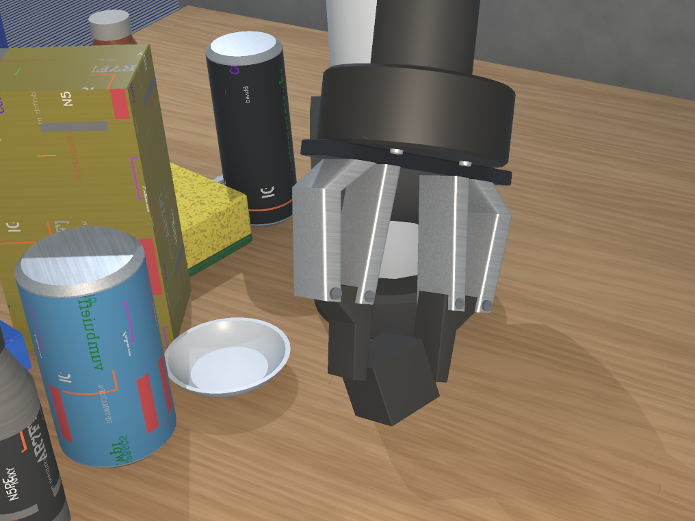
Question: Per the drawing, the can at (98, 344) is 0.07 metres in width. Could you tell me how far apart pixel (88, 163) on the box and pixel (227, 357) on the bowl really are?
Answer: Around 0.158 metres.

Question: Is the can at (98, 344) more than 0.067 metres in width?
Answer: Yes.

